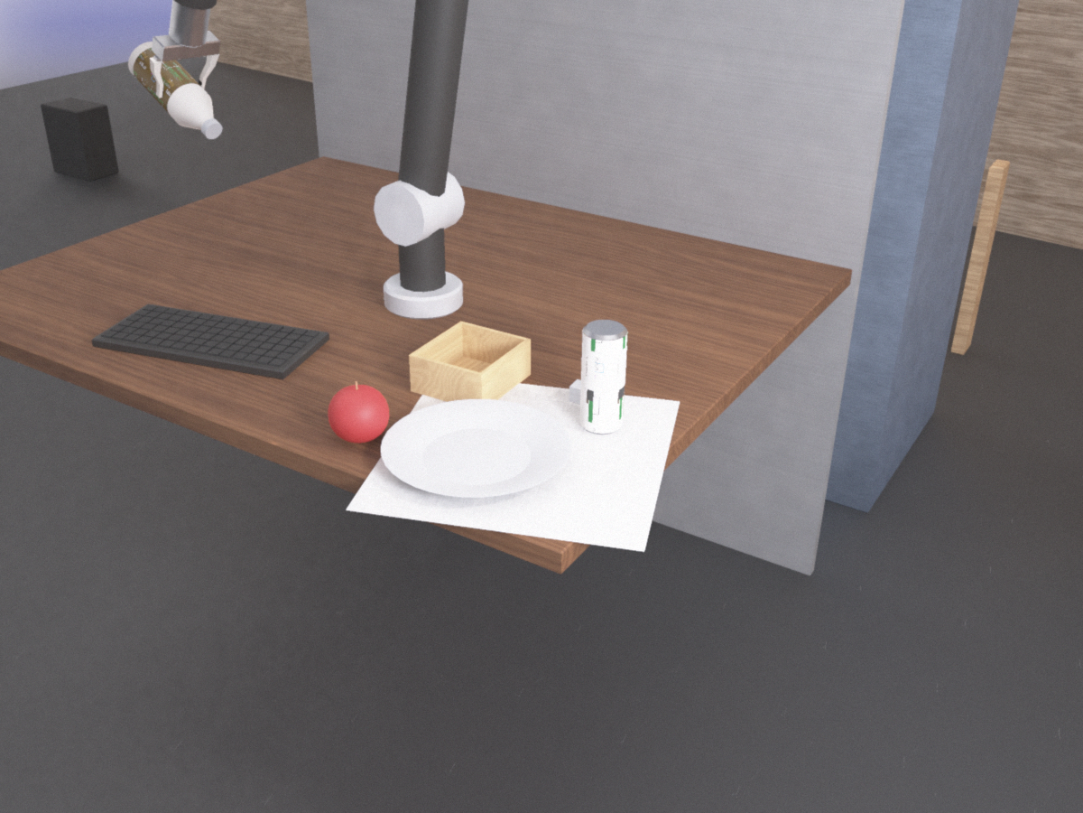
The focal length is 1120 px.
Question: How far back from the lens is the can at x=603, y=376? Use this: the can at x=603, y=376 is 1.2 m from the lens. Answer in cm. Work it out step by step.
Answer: Depth = 120.0 cm (given)
There's nothing to calculate: the depth is 120.0 cm.
